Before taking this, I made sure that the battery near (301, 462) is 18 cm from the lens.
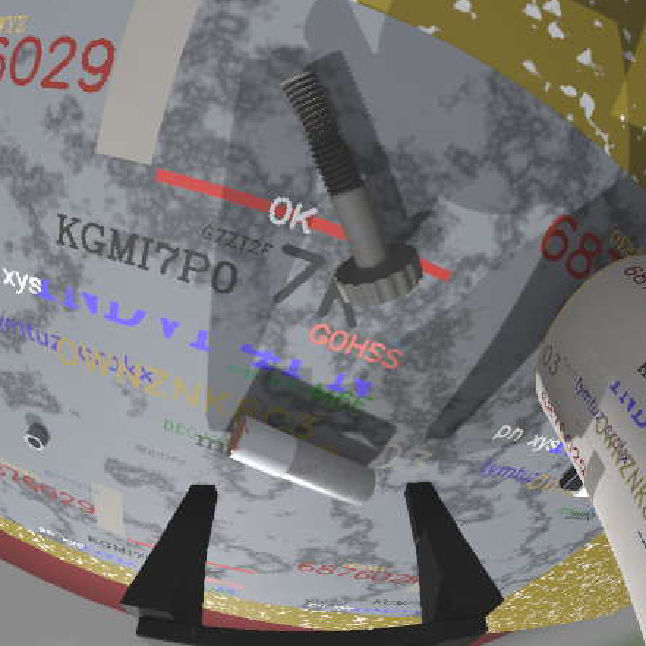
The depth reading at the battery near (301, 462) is 18 cm.
